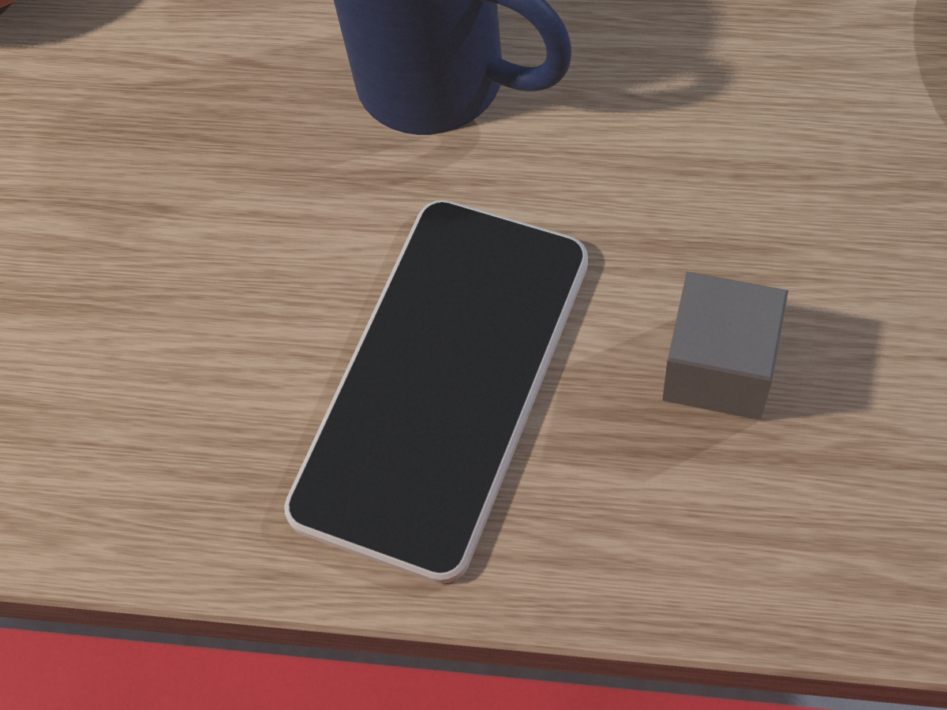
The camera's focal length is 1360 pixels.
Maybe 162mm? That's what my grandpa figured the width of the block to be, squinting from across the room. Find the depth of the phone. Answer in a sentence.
Measured from the camera, the phone is 521mm away.
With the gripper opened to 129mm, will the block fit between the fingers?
Yes
